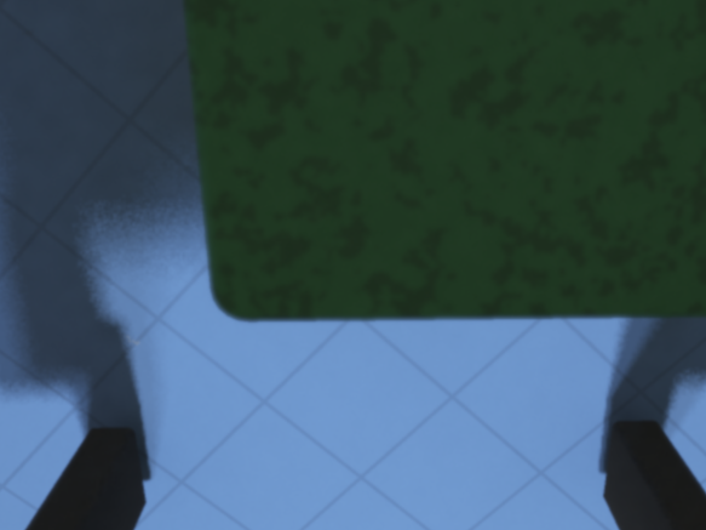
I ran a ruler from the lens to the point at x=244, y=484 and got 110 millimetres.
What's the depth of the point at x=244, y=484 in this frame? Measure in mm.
110 millimetres

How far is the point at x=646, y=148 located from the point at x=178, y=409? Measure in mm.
79 millimetres

